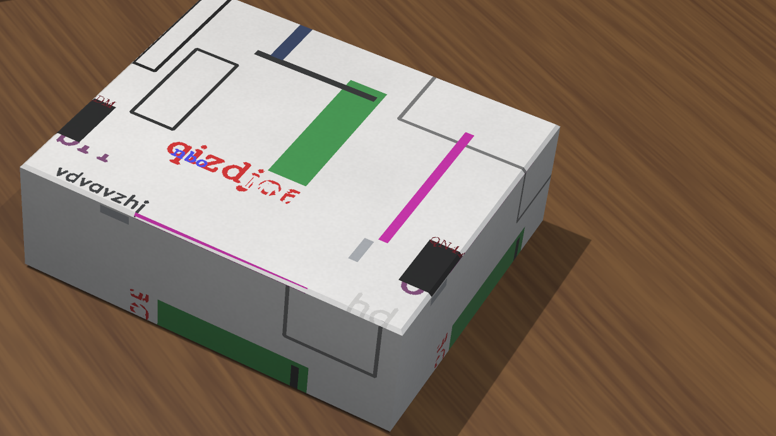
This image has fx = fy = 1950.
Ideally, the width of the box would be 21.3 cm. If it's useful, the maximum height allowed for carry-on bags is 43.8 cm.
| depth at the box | 41.6 cm. |
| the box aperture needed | 9.9 cm. |
